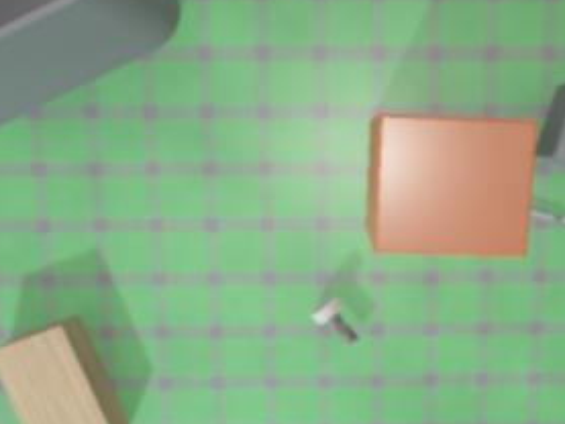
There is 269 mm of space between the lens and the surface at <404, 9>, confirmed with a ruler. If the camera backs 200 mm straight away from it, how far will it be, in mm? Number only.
469
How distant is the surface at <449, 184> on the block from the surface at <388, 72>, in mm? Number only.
87
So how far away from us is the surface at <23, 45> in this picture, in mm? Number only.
211
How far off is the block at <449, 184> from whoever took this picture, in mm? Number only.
204
